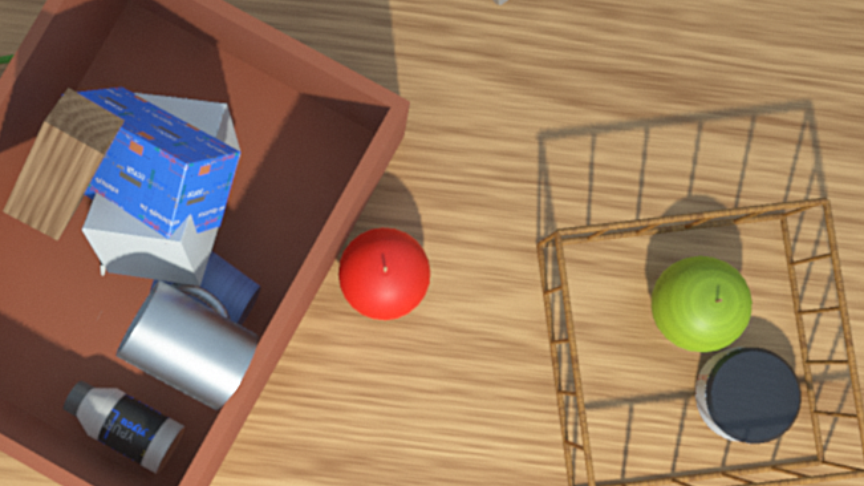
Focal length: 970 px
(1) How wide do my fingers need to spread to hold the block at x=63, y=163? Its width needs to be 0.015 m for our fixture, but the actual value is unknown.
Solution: 0.047 m
